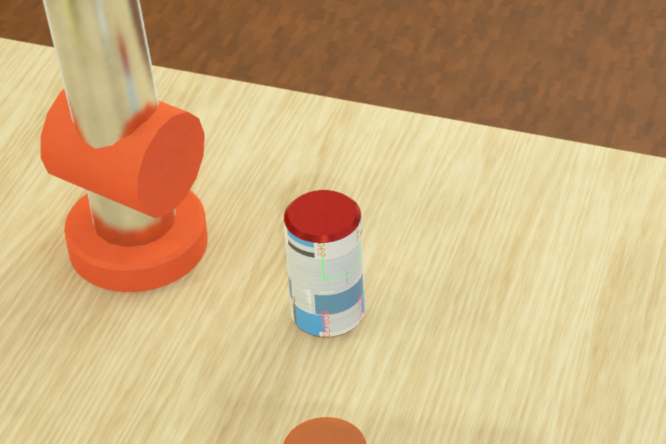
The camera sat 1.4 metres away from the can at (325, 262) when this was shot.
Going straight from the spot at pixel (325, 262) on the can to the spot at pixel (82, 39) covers 0.3 metres.
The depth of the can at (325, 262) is 1.4 metres.
